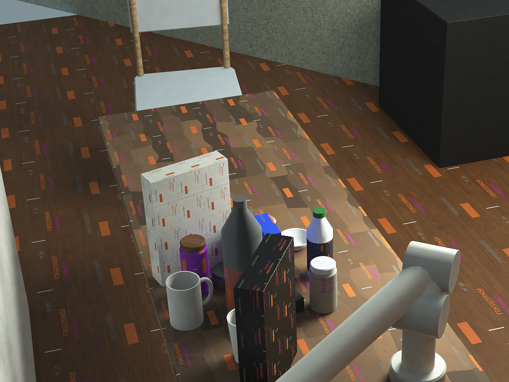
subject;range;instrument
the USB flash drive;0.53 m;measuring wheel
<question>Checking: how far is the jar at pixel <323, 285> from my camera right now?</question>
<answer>2.09 m</answer>
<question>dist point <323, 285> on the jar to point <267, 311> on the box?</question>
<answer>0.35 m</answer>
